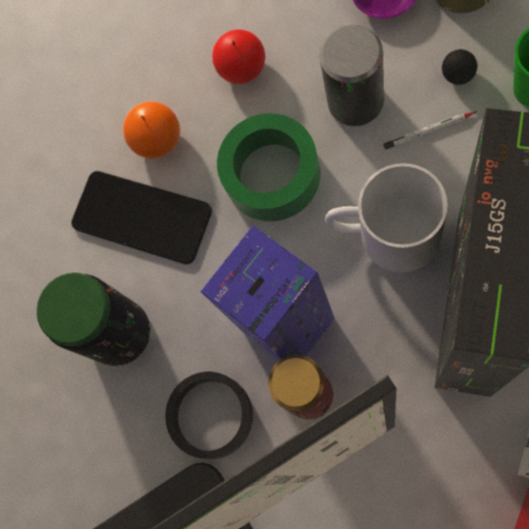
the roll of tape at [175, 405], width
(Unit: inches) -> 3.7 inches
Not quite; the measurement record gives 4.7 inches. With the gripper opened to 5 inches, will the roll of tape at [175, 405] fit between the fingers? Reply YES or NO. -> YES
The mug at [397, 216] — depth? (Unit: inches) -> 46.7 inches
